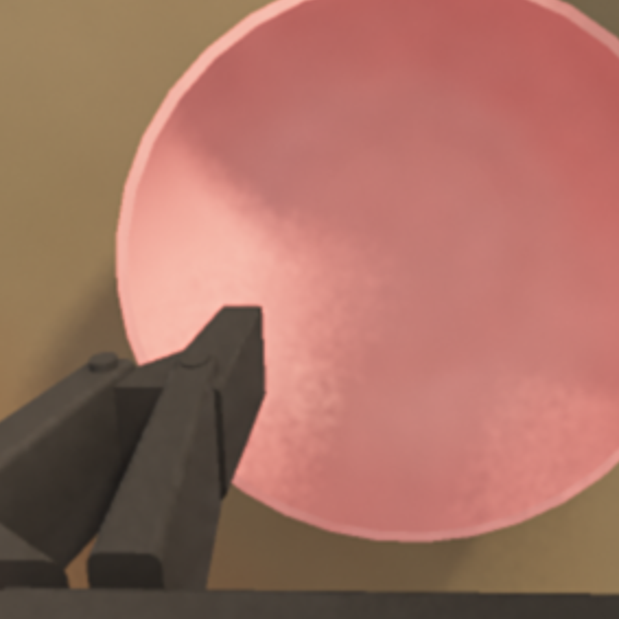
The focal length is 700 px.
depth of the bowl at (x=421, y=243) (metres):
0.23
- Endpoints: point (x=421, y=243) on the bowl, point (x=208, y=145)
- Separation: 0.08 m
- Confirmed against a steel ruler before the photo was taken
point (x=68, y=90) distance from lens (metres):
0.24
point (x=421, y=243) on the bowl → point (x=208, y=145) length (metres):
0.08
